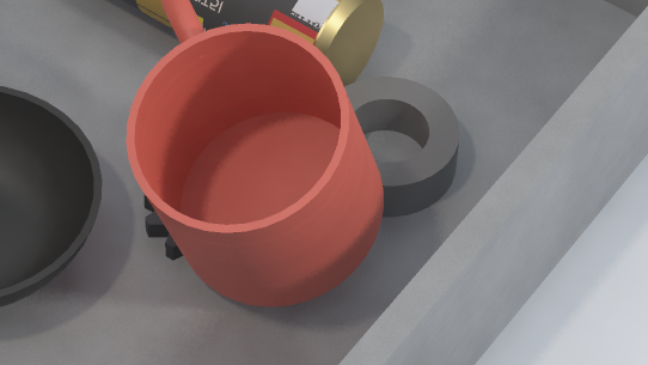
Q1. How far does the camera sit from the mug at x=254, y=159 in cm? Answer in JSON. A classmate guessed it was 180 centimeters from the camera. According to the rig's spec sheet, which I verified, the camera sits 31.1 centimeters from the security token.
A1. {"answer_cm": 102.8}

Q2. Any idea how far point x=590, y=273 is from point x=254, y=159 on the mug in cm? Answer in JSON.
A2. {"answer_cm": 13.5}

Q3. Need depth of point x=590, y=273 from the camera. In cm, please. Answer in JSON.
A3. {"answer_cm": 103.8}

